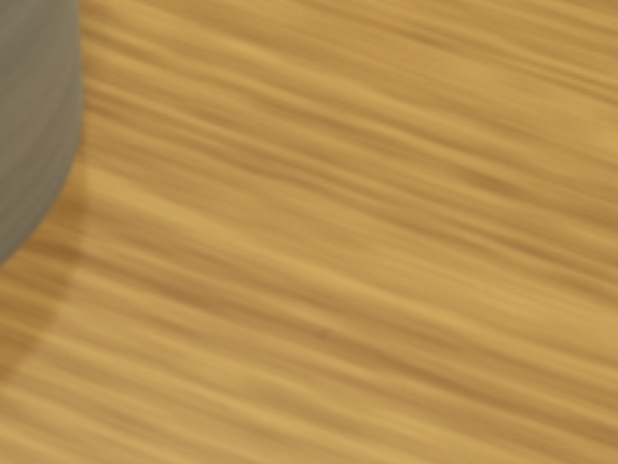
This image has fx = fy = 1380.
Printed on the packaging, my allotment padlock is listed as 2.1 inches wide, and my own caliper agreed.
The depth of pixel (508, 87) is 8.6 inches.
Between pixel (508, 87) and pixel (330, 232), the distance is 1.6 inches.
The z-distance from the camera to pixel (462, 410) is 7.3 inches.
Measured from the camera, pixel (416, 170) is 8.1 inches away.
